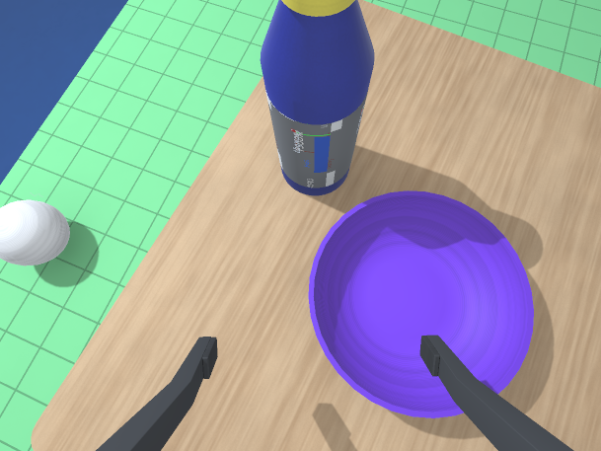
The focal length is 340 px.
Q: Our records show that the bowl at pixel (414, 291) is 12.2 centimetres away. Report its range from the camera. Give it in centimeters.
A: 12.2 centimetres.
